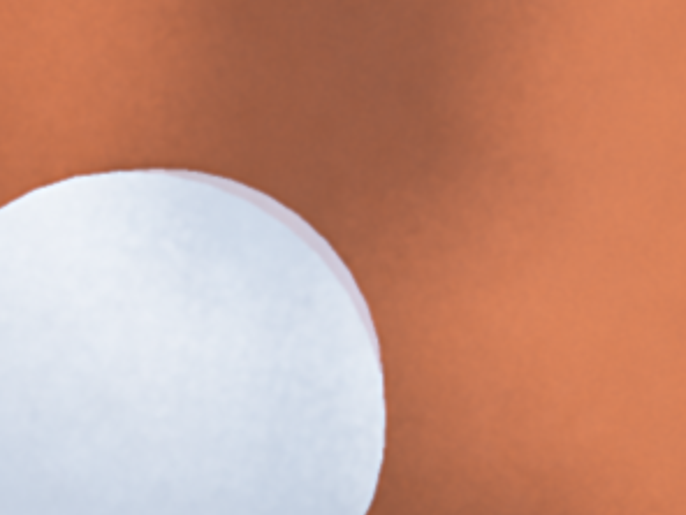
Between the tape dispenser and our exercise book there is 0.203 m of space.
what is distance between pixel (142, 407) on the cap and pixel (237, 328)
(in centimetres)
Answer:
The segment joining pixel (142, 407) on the cap and pixel (237, 328) has a length of 1.4 centimeters.
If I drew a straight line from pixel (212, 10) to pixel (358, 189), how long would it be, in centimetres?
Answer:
As the crow flies, pixel (212, 10) to pixel (358, 189) is 2.8 centimeters.
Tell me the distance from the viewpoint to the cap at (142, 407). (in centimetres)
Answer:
The z-distance from the camera to the cap at (142, 407) is 10.6 centimeters.
